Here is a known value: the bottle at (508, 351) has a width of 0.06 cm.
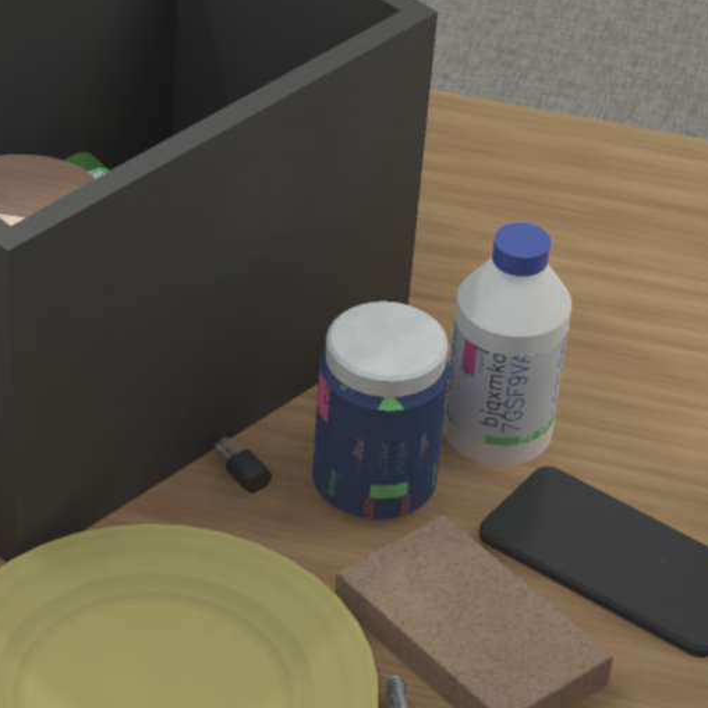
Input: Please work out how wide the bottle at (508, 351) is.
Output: That 0.06 cm doesn't fit this picture. I'd estimate 0.06 m.
